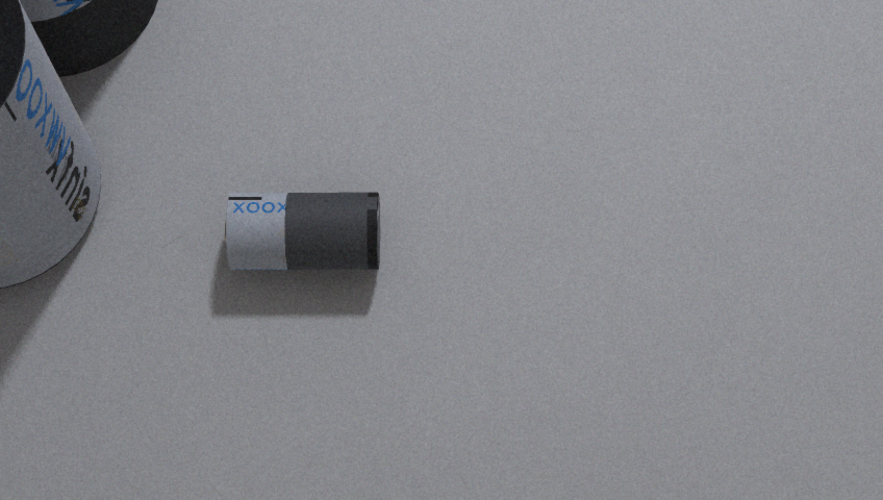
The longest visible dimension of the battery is 5 cm.
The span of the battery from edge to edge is 2.5 cm.
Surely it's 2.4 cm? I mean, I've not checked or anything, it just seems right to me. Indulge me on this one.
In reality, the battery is 2.5 cm wide.
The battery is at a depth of 47.3 cm.
